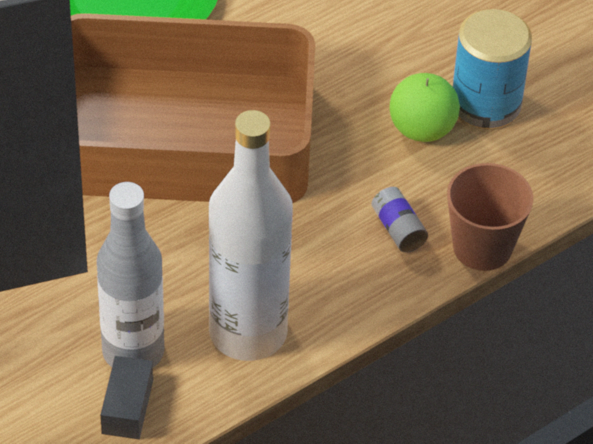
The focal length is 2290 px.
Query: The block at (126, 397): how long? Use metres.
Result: roughly 0.08 m
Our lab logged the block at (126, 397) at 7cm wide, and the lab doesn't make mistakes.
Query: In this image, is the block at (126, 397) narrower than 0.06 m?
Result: no
